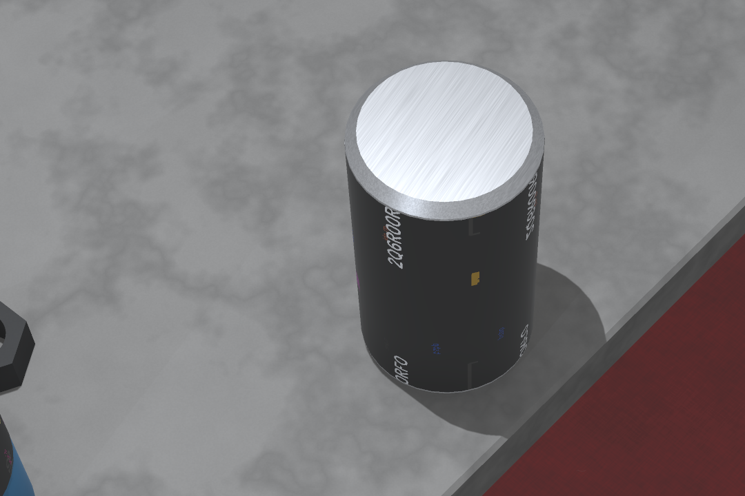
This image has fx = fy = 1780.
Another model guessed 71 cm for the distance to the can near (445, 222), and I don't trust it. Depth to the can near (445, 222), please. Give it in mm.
Its depth is about 568 millimeters.
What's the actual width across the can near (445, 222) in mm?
Roughly 64 millimeters.
